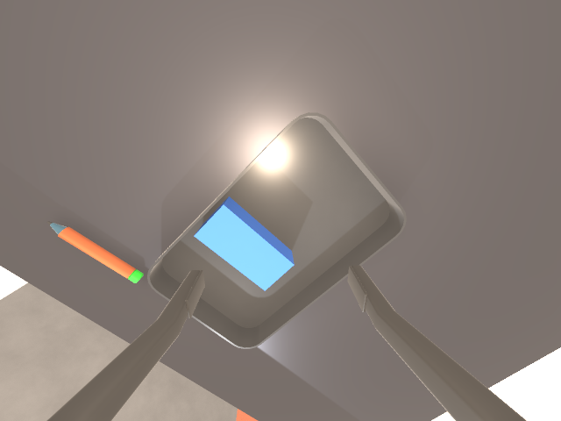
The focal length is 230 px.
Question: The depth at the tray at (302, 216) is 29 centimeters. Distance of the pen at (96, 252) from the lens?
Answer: 28.5 centimeters

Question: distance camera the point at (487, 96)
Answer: 25.6 centimeters

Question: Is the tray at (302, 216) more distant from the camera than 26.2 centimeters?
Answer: Yes

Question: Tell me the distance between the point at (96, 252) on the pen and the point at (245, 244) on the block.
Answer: 19.3 centimeters

